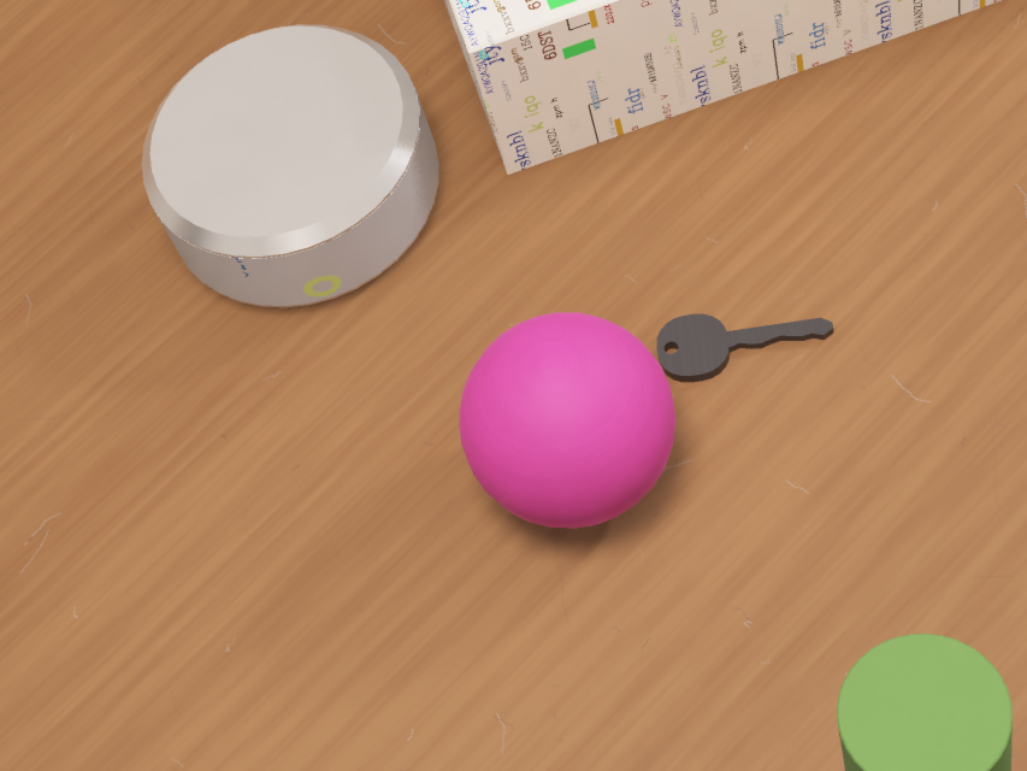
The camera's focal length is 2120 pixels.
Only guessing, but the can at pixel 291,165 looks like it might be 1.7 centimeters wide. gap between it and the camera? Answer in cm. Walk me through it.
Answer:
Real size ≈ 8.3 cm
Edges: (160, 221), (422, 112)
Size in pixels = sqrt((422 - 160)^2 + (221 - 112)^2) = 284 px
Distance = focal length * real size / size in pixels = 2120 * 8.3 / 284 = 62.0 cm
